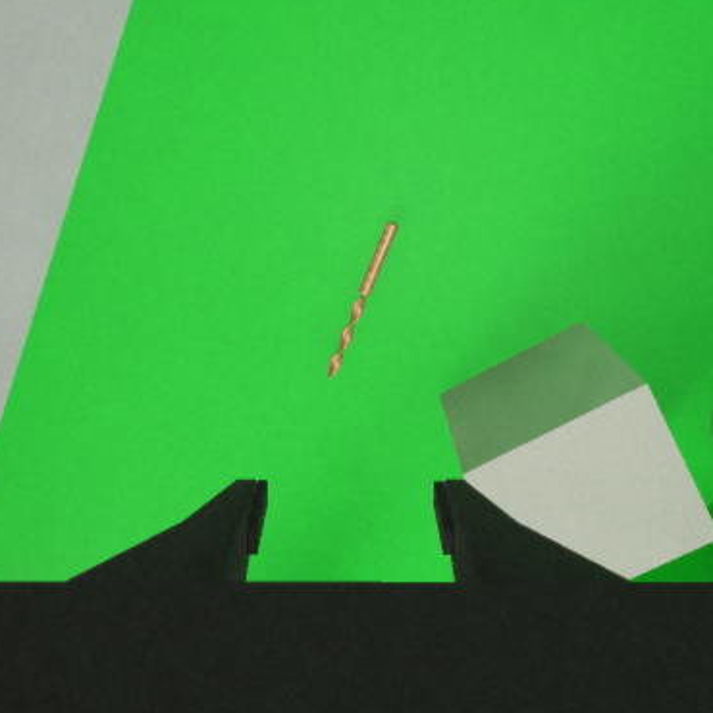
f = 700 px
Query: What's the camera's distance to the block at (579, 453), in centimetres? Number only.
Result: 16.9
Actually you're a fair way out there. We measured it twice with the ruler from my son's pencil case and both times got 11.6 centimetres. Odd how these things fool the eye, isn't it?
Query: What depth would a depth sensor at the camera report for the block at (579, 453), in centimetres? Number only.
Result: 11.6
